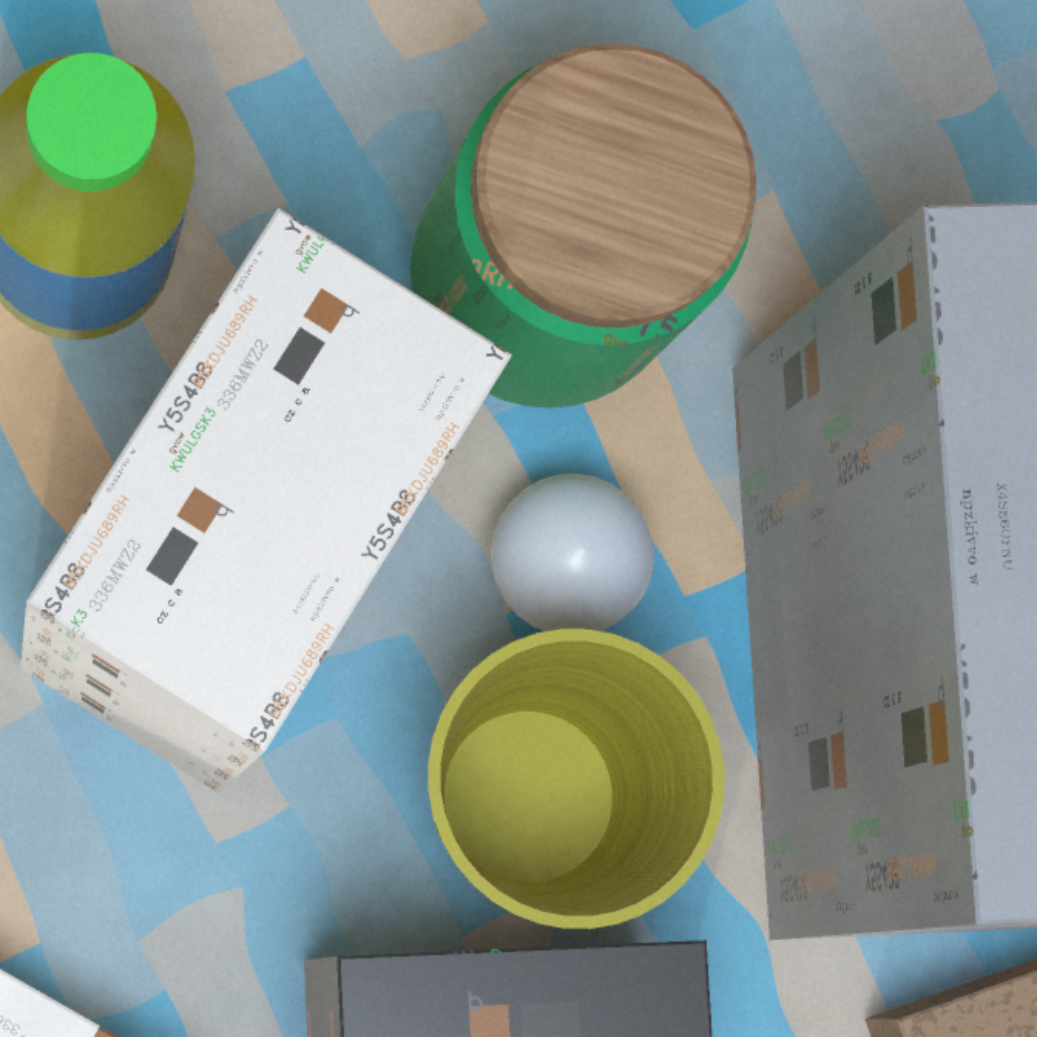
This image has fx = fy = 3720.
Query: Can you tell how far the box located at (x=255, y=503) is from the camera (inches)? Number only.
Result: 32.6
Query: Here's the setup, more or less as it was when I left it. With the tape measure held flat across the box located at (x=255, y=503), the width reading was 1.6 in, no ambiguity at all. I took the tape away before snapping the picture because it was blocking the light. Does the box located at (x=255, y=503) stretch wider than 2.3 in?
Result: nope
